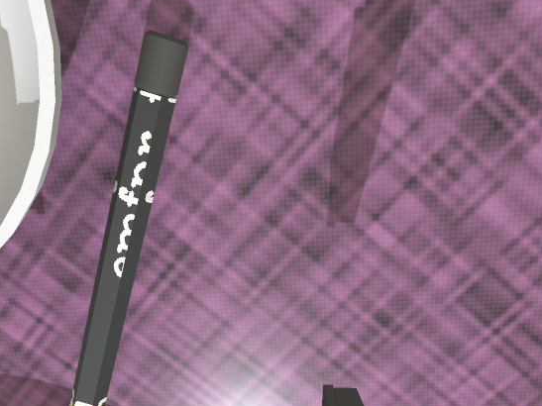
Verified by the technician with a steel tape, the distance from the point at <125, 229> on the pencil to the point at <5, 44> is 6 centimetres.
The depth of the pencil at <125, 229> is 12 centimetres.
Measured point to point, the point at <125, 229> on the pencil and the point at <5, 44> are 6 centimetres apart.
